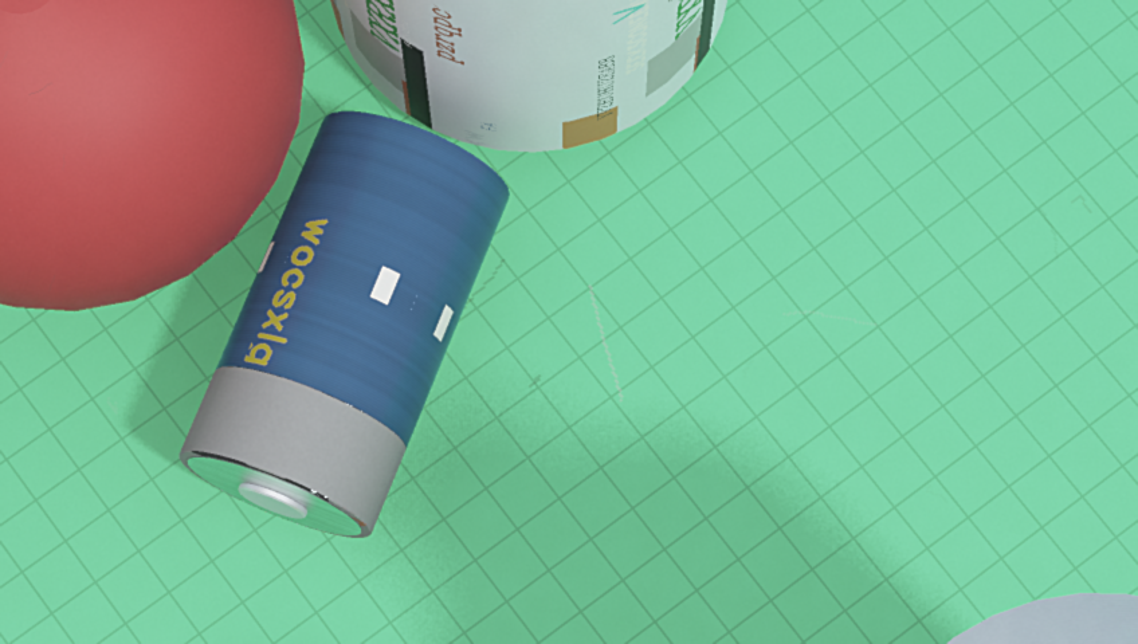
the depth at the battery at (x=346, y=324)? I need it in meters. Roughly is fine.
0.5
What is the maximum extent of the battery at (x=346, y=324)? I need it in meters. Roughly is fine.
0.07
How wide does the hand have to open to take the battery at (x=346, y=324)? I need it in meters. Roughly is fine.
0.03
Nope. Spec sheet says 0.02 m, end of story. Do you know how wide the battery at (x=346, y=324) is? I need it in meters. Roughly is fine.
0.02
